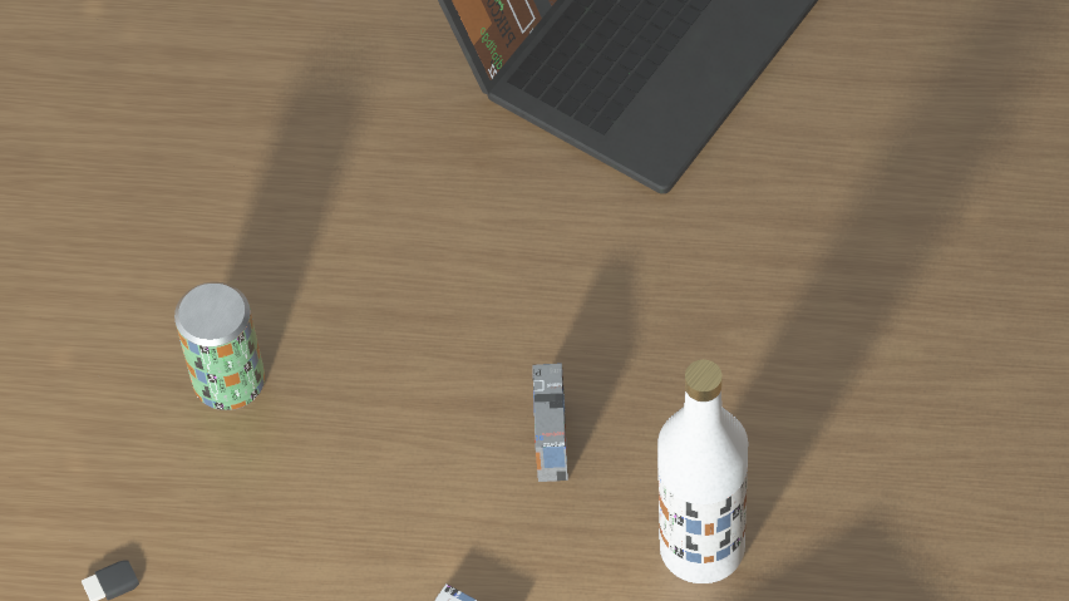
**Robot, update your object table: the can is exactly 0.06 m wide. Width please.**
0.06 m wide.

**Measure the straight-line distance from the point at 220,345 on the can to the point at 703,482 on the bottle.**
It comes to 0.43 m.

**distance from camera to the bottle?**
2.55 m from the camera.

